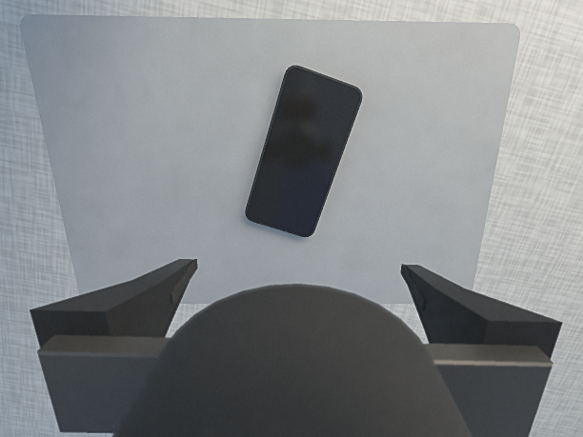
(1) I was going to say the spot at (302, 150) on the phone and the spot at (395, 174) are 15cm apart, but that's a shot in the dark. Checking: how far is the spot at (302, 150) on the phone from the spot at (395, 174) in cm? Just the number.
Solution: 9
